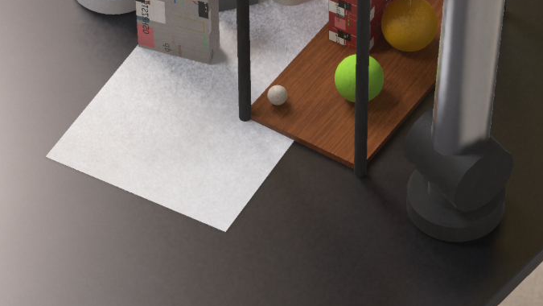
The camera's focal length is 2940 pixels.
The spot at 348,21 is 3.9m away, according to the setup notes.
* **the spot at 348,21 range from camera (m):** 3.9
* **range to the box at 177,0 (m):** 3.9
